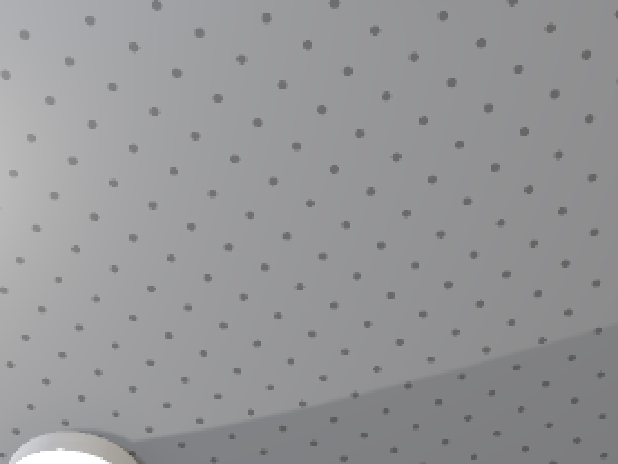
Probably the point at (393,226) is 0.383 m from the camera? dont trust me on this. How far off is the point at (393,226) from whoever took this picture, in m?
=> 0.46
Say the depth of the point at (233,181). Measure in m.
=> 0.448
